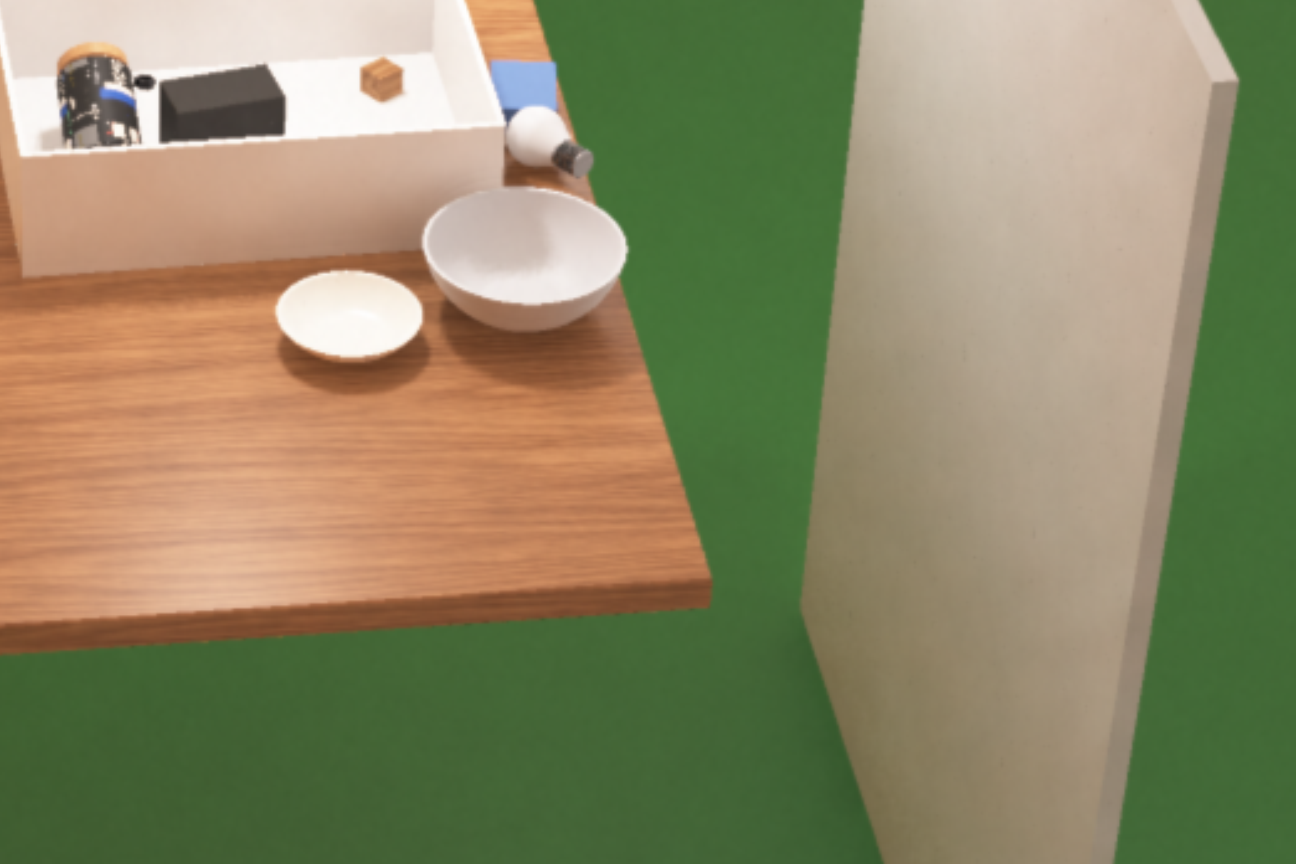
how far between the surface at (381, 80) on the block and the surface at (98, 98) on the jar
Approximately 0.9 feet.
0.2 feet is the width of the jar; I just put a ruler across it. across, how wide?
0.2 feet wide.
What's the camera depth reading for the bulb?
It's 13.2 feet away.
